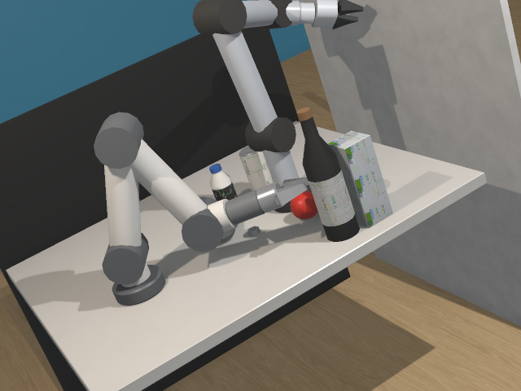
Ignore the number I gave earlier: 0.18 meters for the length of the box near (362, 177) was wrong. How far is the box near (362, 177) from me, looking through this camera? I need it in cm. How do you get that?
Real size ≈ 20.8 cm
Endpoints: (346, 133), (380, 221)
Size in pixels = √((380 - 346)² + (221 - 133)²) = 94 px
Focal length ≈ 840 px
Distance = focal length · real size / size in pixels = 840 · 20.8 / 94 = 185.9 cm
